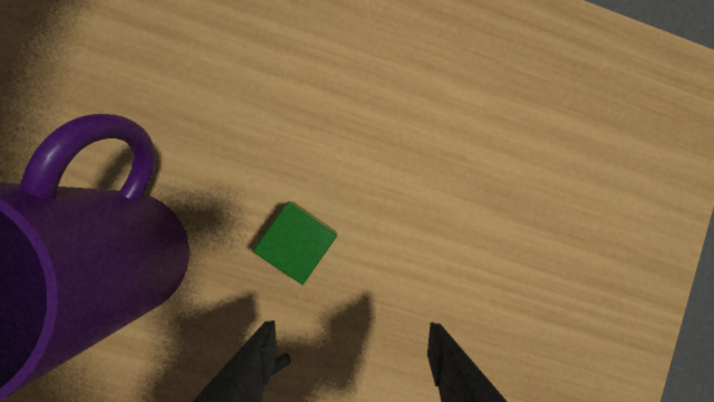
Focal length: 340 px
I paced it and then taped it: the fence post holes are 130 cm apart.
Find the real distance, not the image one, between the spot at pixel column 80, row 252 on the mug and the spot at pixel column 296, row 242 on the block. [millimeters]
87 mm
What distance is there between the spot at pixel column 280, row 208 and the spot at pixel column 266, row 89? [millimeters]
72 mm
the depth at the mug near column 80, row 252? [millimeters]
118 mm
